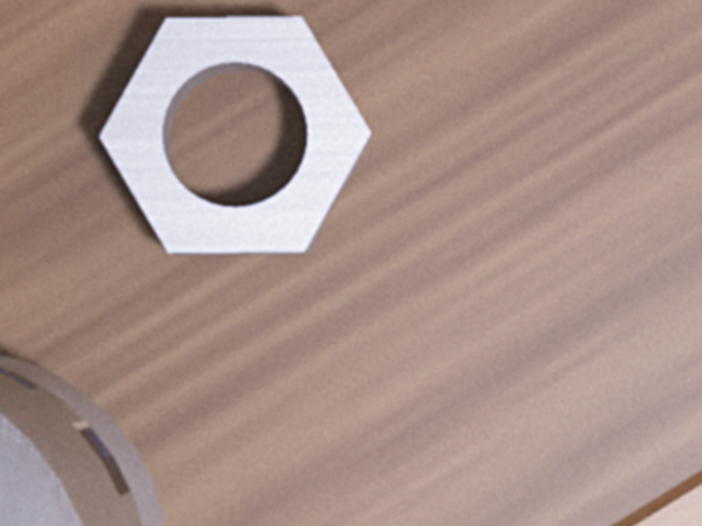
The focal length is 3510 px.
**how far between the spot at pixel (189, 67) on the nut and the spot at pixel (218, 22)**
approx. 0.3 inches

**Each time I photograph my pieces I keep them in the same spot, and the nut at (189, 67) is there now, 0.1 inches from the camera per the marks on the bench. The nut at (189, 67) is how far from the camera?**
It looks closer to 18.9 inches, so I'd double-check that 0.1 inches.

